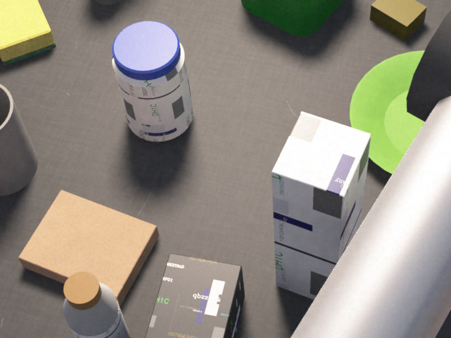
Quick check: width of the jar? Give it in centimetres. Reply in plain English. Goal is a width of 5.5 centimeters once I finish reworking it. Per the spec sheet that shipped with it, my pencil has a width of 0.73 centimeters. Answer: It's about 7.1 cm across.
